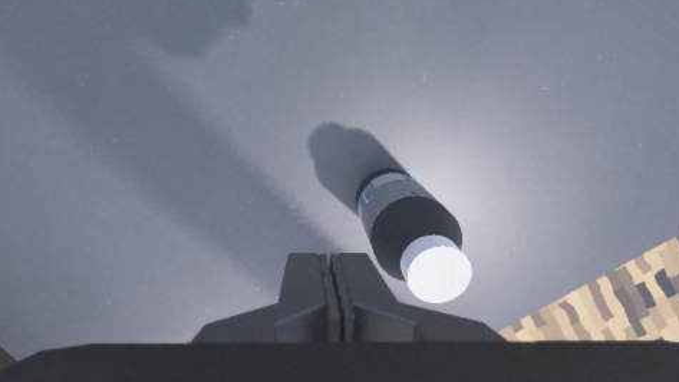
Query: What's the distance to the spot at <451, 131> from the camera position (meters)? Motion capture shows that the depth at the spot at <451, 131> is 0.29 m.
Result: 0.29
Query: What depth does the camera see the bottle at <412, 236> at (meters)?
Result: 0.201
